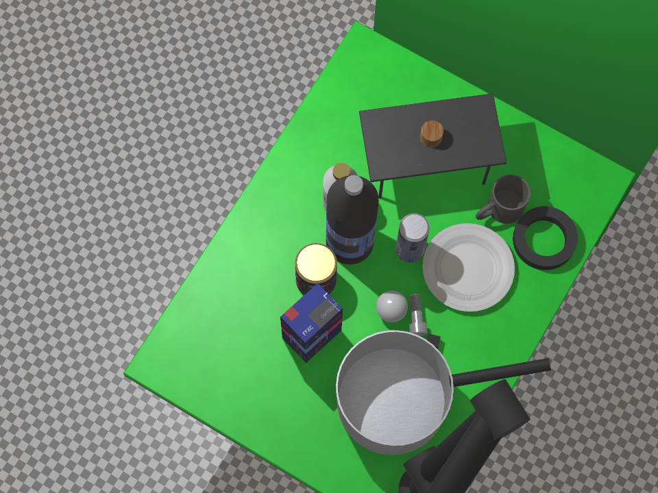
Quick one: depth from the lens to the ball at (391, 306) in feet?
8.4ft
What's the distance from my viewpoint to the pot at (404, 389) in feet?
8.4ft
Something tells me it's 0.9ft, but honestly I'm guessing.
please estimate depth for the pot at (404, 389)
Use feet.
8.4ft
